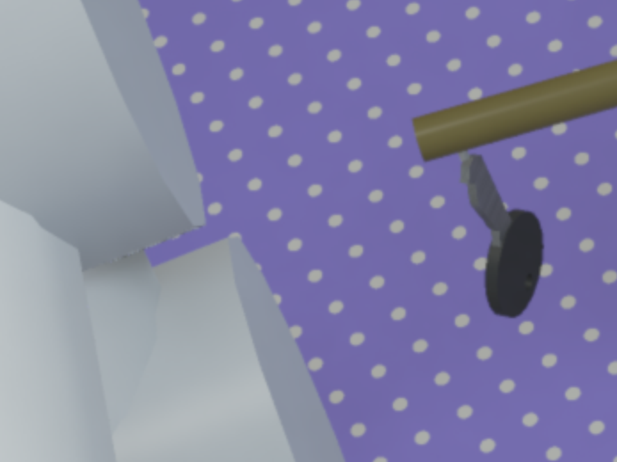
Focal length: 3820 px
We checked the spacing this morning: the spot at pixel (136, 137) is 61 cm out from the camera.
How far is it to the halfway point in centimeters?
30.5 cm.
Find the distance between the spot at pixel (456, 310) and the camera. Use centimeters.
About 90.1 cm.
